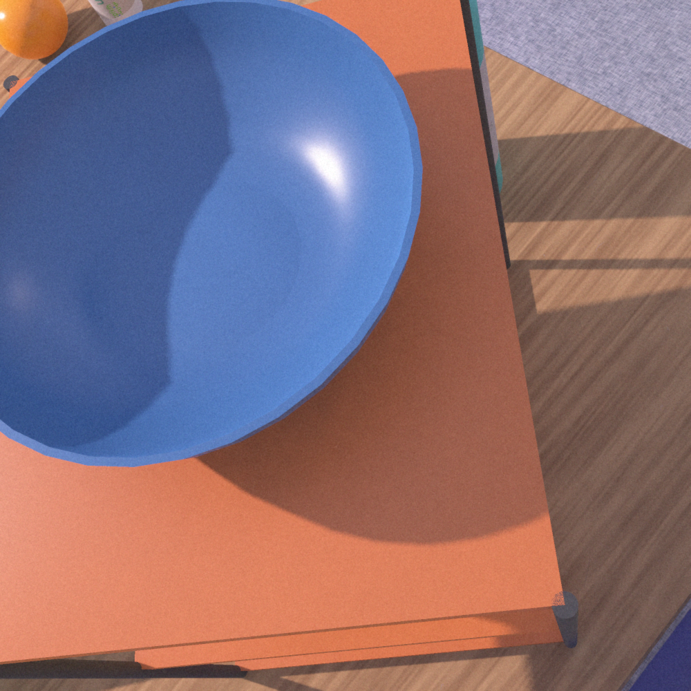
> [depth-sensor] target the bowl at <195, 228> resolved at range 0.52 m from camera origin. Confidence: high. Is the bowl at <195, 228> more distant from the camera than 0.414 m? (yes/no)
Yes.
